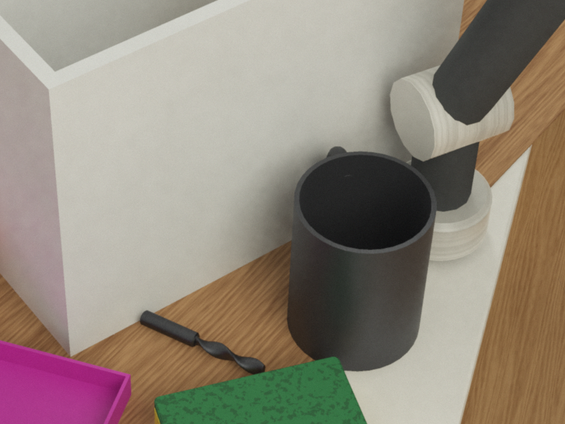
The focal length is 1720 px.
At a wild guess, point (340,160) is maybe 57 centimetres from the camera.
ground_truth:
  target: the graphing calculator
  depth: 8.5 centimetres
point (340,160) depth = 103 centimetres
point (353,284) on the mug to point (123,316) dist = 16 centimetres
